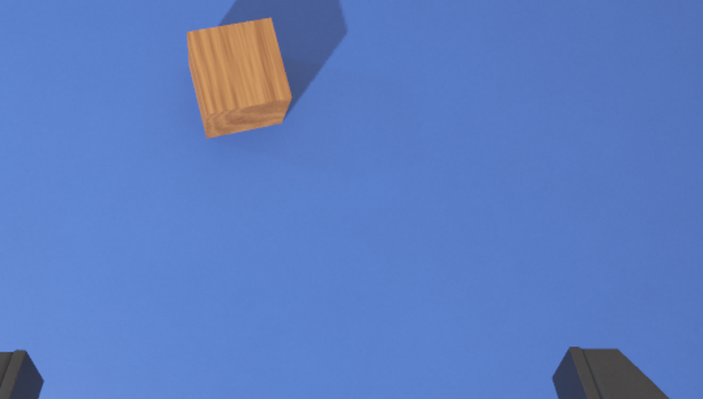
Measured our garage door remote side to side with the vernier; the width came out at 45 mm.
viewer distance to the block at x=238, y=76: 294 mm
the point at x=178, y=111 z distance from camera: 327 mm
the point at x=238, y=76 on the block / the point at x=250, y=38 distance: 21 mm
